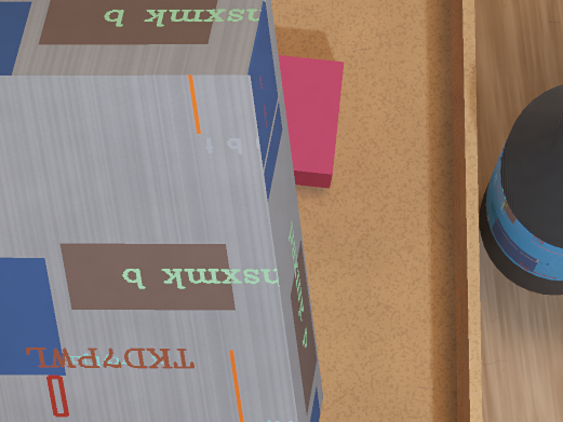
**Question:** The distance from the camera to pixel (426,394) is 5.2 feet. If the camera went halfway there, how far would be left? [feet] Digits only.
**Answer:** 2.6

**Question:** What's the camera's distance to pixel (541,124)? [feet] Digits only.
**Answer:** 4.8

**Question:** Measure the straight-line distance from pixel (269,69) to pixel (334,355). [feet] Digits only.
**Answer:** 0.6

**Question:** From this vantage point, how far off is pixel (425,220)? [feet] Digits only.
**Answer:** 5.2

